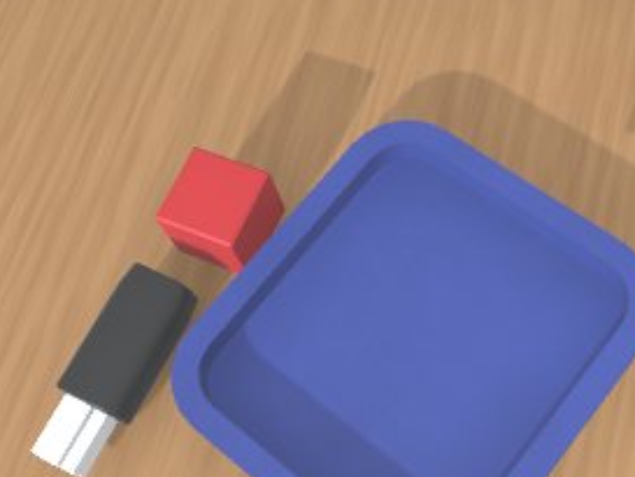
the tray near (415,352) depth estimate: 19.7 centimetres
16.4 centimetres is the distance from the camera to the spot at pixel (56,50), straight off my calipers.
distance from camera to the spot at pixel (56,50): 16.4 centimetres
